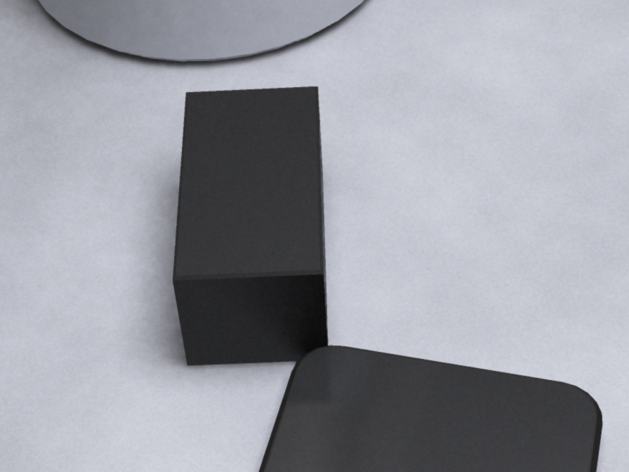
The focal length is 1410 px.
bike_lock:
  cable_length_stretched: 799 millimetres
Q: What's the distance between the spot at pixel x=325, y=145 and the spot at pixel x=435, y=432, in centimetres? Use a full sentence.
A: Measured in 3D, the distance from the spot at pixel x=325, y=145 to the spot at pixel x=435, y=432 is 11.5 centimeters.
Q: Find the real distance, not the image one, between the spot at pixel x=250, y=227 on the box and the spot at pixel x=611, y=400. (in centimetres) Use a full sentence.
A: The spot at pixel x=250, y=227 on the box and the spot at pixel x=611, y=400 are 9.9 centimeters apart.
